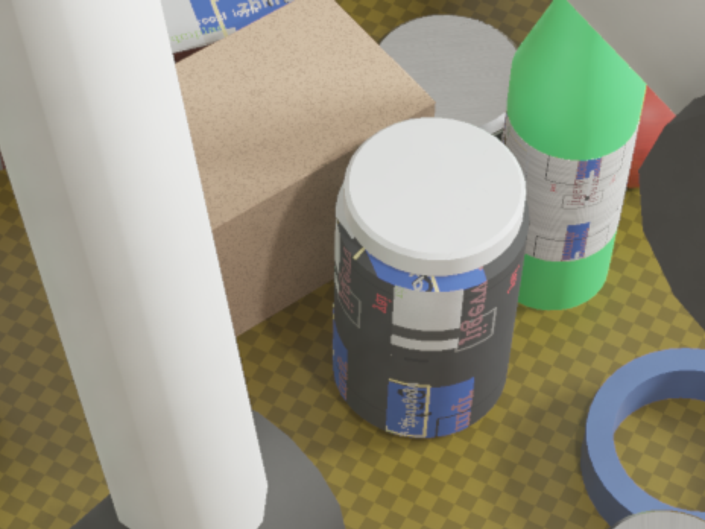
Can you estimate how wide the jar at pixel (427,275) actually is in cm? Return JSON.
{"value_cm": 8}
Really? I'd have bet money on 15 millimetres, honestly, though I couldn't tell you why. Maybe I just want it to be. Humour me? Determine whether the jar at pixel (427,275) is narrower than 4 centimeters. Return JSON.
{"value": false}
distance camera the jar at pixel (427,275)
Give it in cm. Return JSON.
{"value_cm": 86.6}
